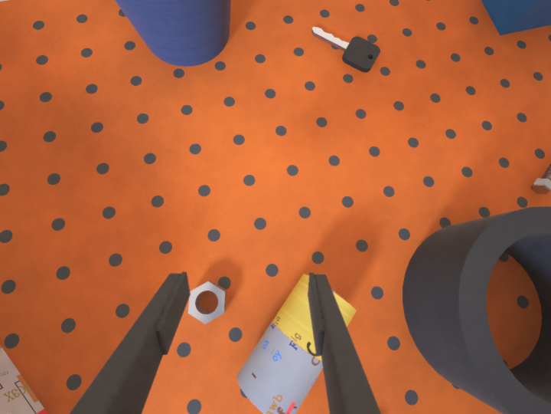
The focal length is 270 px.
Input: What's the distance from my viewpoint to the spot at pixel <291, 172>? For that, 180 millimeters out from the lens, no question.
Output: 180 millimeters
